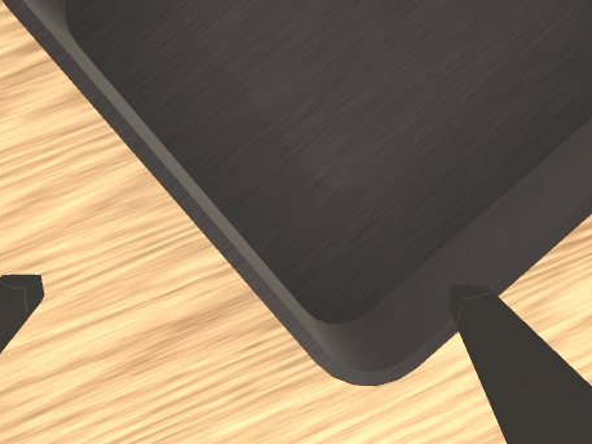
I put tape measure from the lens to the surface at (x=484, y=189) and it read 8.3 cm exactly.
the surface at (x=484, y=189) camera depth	8.3 cm
